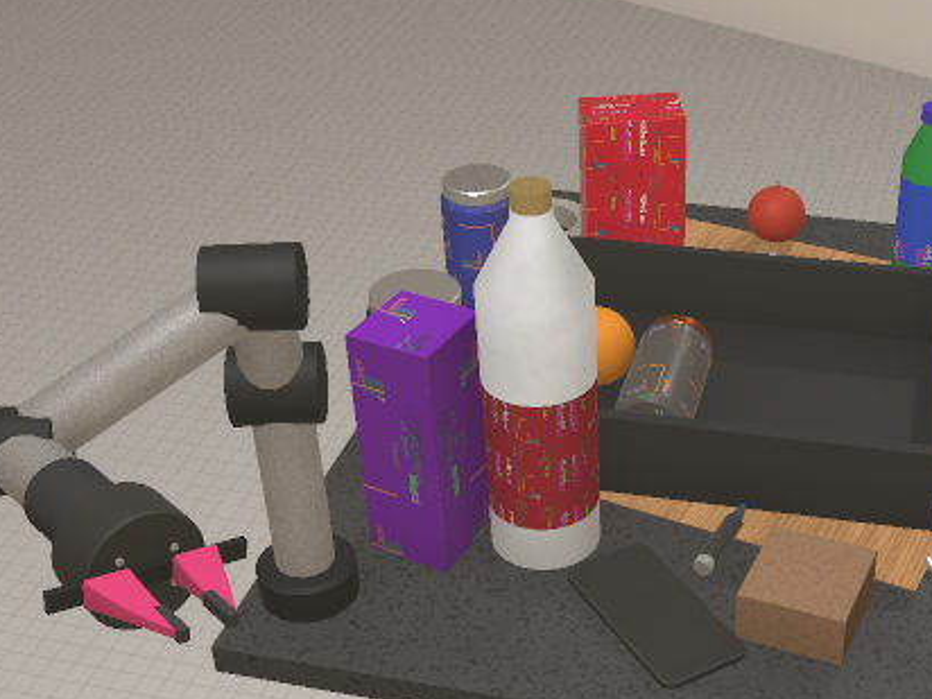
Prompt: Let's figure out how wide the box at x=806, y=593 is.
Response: Roughly 0.087 meters.

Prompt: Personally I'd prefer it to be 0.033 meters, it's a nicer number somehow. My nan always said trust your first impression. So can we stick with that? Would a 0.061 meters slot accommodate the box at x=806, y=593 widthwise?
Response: No.

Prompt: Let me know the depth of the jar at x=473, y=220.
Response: Roughly 1.507 meters.

